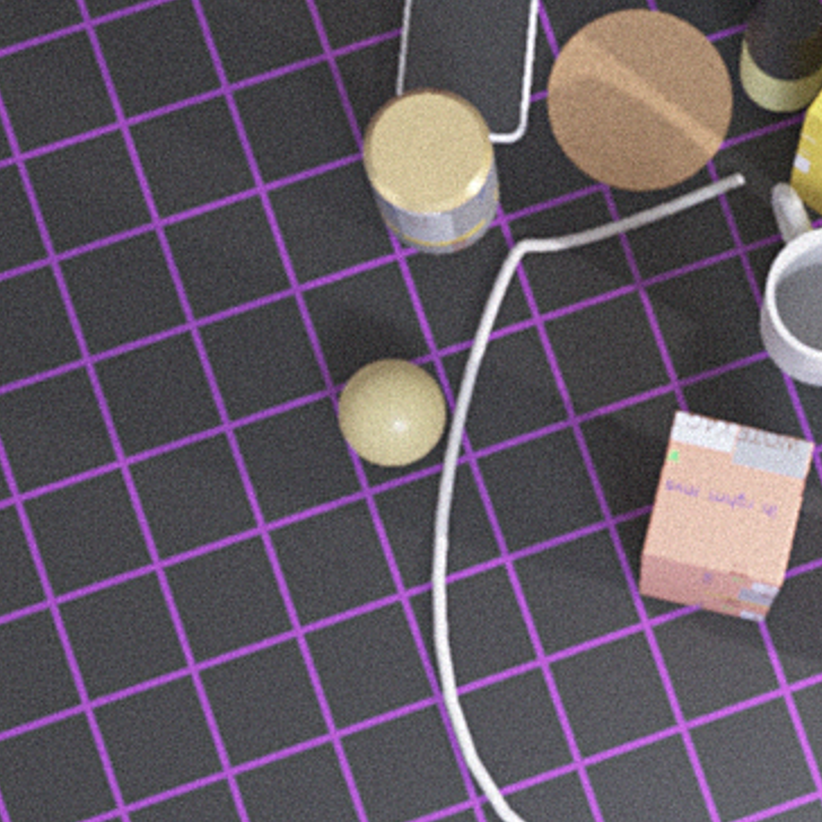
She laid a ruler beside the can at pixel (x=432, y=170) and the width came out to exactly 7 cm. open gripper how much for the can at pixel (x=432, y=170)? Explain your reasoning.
Physical size ≈ 7.0 cm (your figure)
So the width is 7.0 cm.
